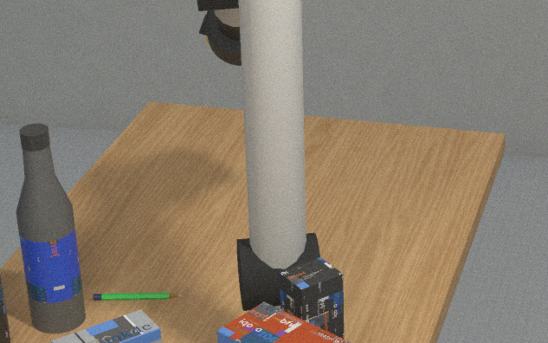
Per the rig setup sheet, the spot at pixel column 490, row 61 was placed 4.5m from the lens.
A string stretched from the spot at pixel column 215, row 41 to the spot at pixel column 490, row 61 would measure 2.8m.
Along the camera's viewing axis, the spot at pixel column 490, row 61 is 4.5m out.
